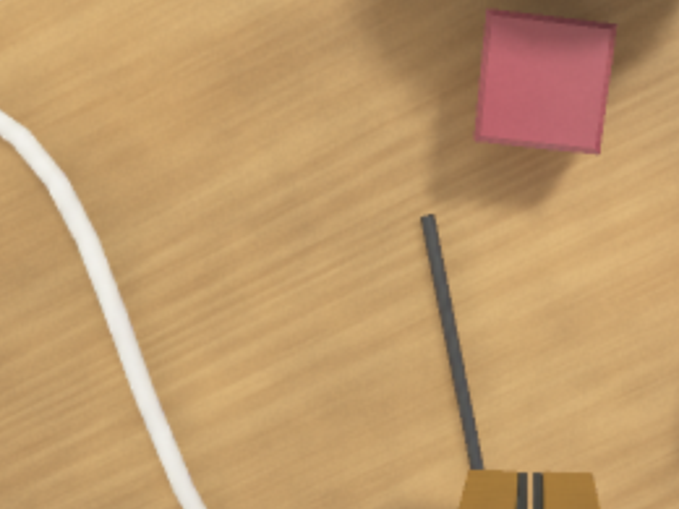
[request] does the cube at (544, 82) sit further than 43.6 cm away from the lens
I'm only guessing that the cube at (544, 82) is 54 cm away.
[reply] Nope
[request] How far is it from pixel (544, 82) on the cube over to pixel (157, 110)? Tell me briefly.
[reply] Straight line: 8.8 cm.
